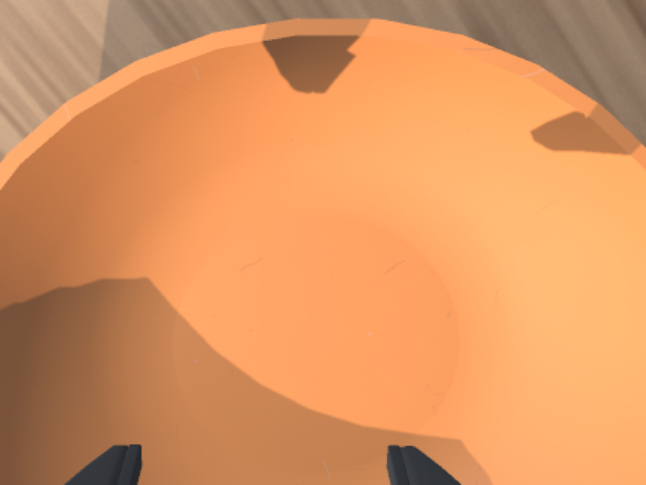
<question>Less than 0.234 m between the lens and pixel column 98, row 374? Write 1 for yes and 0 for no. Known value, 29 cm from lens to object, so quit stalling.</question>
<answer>0</answer>
